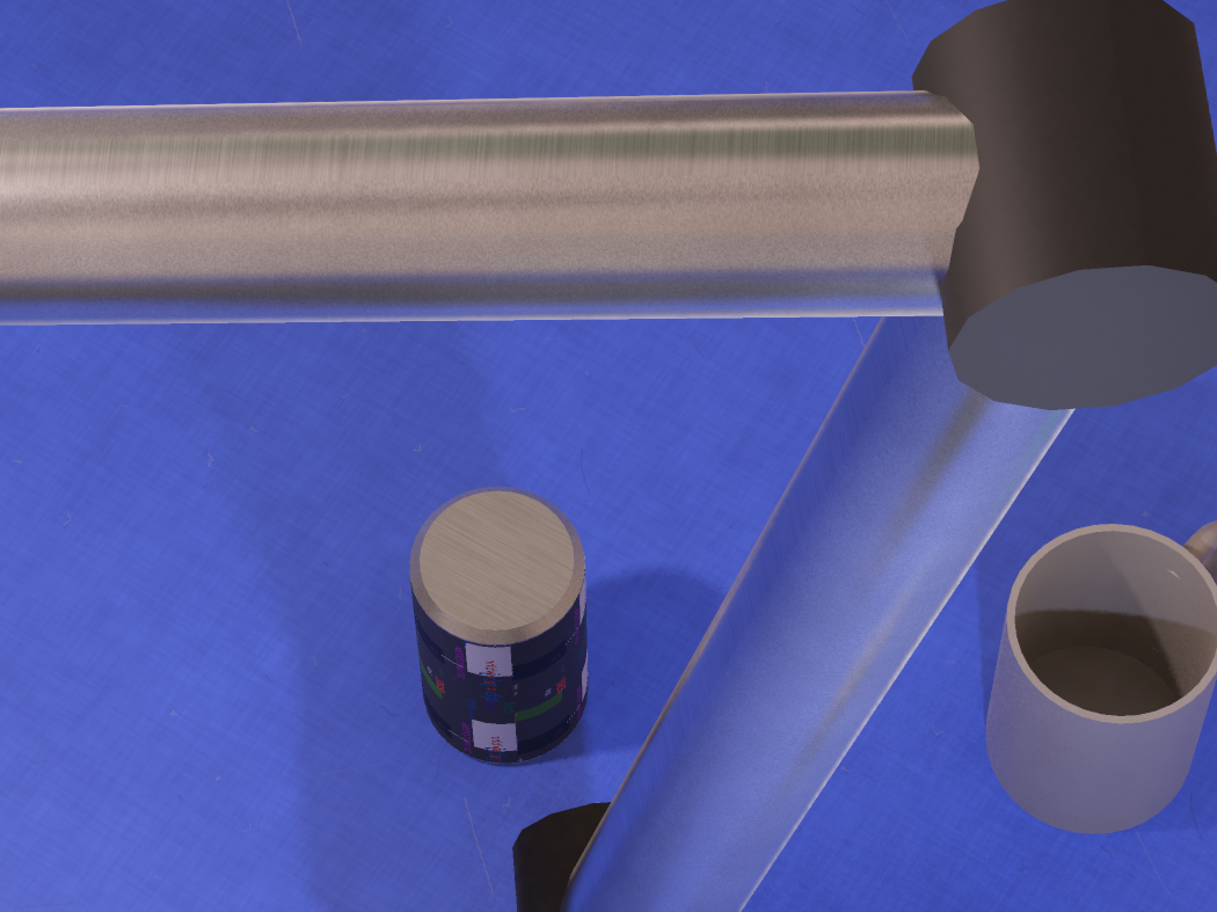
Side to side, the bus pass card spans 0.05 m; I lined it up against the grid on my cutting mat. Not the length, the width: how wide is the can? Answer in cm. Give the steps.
Distance from the camera ≈ 159.5 cm
Edge pixels: (416, 628), (585, 622)
Apparent span = √((585 - 416)² + (628 - 622)²) = 169 px
Focal length ≈ 4220 px
Physical span = distance from the camera × apparent span / focal length = 159.5 × 169 / 4220 = 6.4 cm
